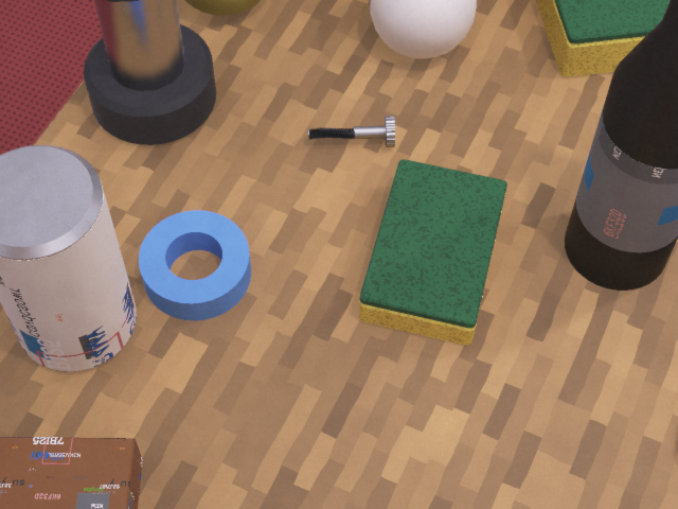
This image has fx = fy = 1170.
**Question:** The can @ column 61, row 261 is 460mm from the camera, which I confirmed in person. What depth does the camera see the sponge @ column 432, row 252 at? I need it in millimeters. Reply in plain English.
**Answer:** Relative to the camera, the sponge @ column 432, row 252 sits at a depth of 546mm.

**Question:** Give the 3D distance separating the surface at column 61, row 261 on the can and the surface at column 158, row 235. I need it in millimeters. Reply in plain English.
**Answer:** Straight-line distance, the surface at column 61, row 261 on the can to the surface at column 158, row 235: 101mm.

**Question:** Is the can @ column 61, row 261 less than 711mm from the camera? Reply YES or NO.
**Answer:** YES

